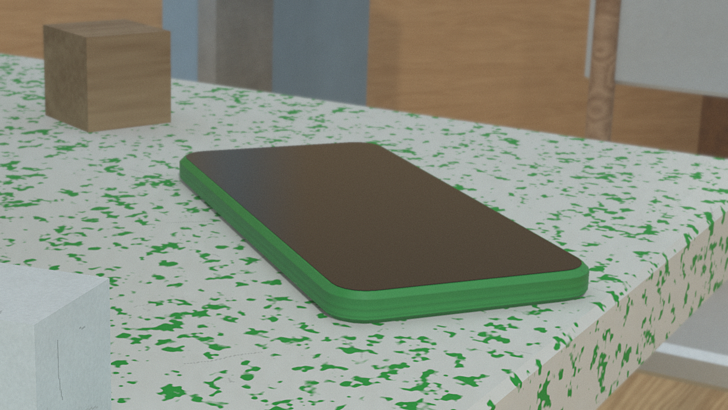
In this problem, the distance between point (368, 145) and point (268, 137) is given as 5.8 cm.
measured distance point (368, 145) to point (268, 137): 5.8 cm.
